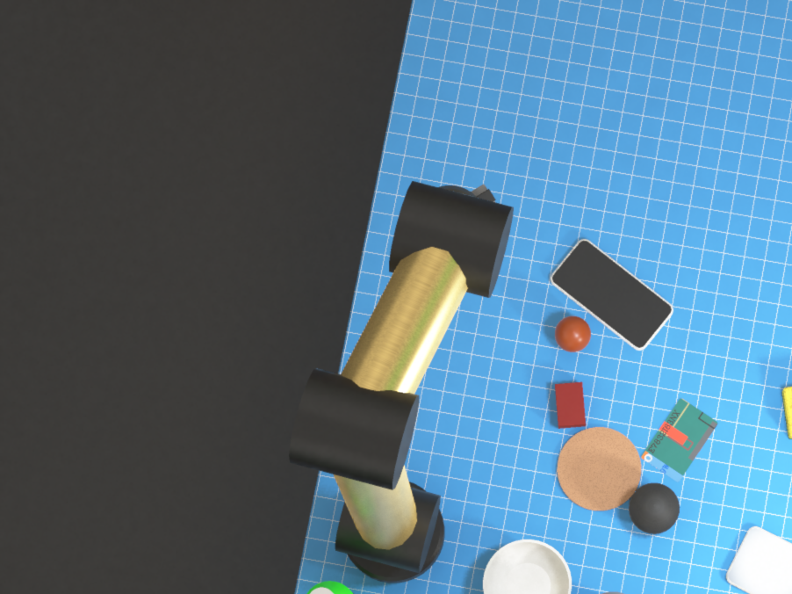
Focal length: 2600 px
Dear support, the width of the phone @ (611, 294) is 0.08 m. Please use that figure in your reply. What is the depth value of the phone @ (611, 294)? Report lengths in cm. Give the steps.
Physical span = 8.0 cm (given)
Endpoints: (594, 316), (629, 272)
Apparent span = sqrt((629 - 594)**2 + (316 - 272)**2) = 56 px
Distance = focal length * physical span / apparent span = 2600 * 8.0 / 56 = 371.4 cm
